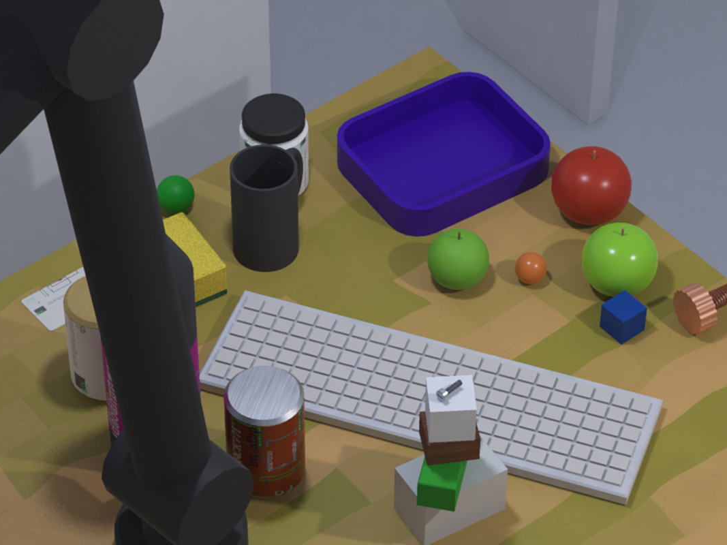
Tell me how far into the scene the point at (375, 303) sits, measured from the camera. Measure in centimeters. 269
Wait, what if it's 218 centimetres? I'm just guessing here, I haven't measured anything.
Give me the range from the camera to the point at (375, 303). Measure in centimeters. 269
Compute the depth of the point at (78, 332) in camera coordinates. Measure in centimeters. 253
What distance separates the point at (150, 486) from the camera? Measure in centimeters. 235
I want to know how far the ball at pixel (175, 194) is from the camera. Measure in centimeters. 275
